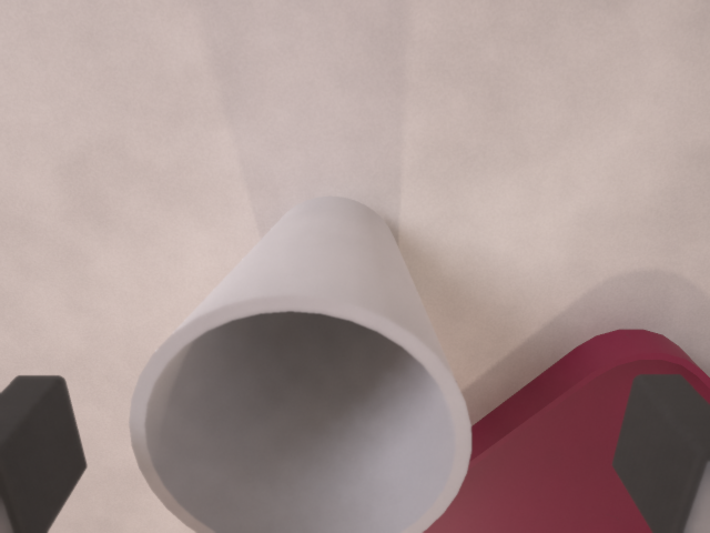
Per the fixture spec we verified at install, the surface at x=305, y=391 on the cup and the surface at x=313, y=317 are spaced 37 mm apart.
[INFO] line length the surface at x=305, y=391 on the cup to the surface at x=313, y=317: 37 mm
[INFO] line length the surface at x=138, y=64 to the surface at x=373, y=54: 72 mm
